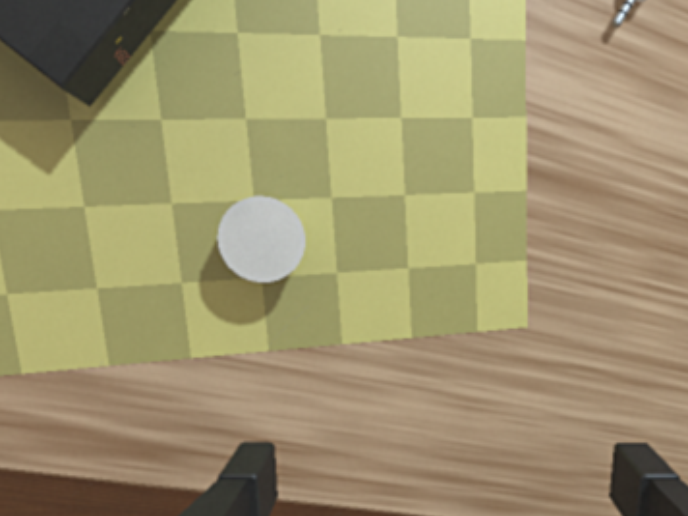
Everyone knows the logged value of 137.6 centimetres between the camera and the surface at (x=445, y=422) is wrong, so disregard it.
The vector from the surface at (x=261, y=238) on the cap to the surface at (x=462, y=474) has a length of 12.4 centimetres.
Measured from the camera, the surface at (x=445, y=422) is 21.8 centimetres away.
